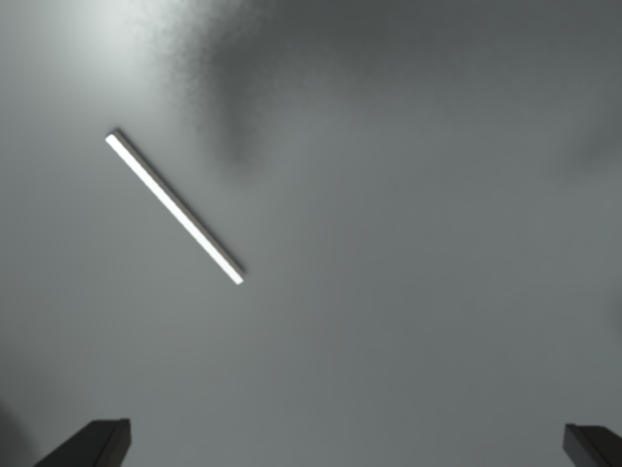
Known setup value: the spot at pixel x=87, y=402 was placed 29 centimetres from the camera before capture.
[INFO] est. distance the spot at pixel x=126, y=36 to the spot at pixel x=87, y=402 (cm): 16.7
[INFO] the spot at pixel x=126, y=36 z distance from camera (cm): 21
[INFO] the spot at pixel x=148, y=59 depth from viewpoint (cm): 21.4
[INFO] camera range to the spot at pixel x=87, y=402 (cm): 29
